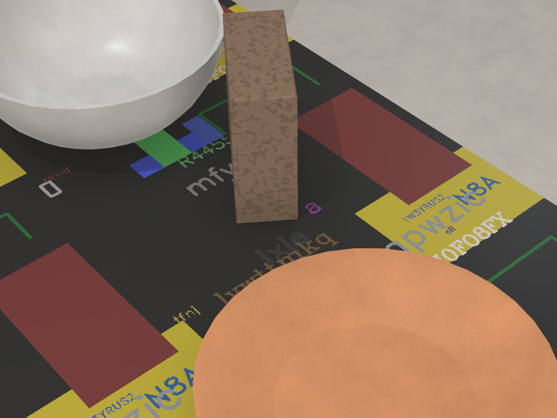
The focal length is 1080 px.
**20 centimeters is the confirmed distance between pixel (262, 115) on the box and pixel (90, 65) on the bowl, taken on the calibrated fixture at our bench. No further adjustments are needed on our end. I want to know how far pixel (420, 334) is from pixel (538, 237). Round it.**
10 centimeters

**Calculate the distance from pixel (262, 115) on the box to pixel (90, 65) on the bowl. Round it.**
20 centimeters

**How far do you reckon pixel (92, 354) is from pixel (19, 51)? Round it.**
24 centimeters

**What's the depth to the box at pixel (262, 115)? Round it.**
56 centimeters

